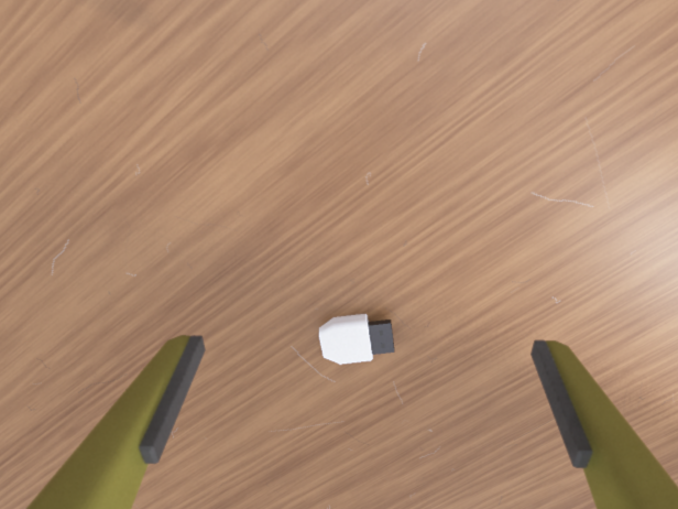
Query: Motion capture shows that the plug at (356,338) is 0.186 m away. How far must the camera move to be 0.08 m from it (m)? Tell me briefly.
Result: It works out to 0.106 m.
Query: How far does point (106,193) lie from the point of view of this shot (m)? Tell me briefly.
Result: Point (106,193) has a depth from the camera of 0.171 m.
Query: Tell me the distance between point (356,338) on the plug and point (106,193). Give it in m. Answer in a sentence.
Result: The straight-line distance between point (356,338) on the plug and point (106,193) is 0.1 m.
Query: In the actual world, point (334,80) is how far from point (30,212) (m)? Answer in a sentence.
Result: The direct distance between point (334,80) and point (30,212) works out to 0.112 m.
